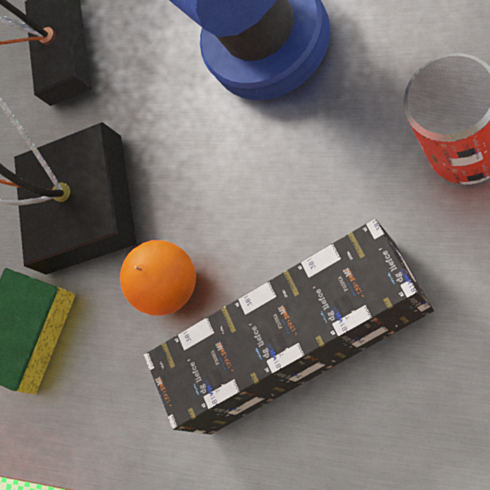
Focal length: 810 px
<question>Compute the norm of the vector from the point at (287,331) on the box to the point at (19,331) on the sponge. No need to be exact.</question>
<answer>30 centimeters or so.</answer>
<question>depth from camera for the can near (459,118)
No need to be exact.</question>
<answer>It's about 62 centimeters away.</answer>
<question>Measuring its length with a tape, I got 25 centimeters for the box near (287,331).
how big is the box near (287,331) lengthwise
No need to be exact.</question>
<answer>Based on your figure, 25 centimeters.</answer>
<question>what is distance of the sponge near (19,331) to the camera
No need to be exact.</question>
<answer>The depth is 86 centimeters.</answer>
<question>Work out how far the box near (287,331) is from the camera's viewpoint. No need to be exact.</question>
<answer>Depth: 70 centimeters.</answer>
